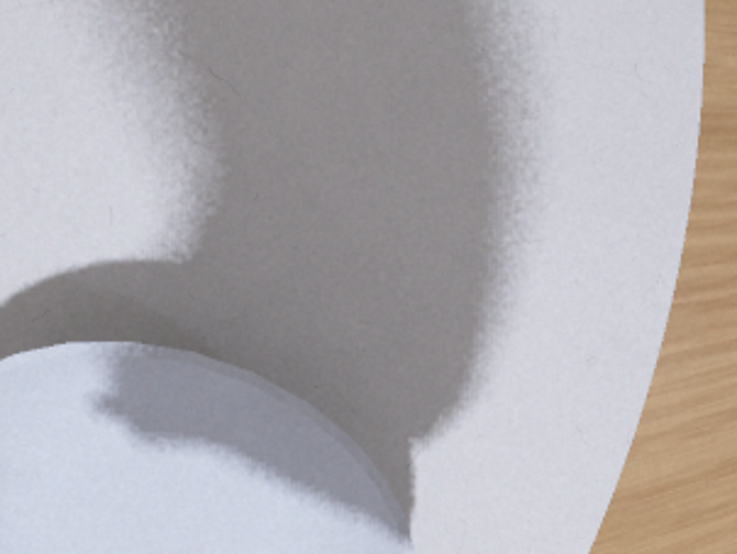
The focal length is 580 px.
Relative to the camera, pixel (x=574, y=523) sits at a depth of 20.5 cm.
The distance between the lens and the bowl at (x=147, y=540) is 17.1 cm.
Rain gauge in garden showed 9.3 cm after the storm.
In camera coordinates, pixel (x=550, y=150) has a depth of 17.4 cm.
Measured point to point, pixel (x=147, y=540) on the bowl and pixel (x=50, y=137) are 13.7 cm apart.
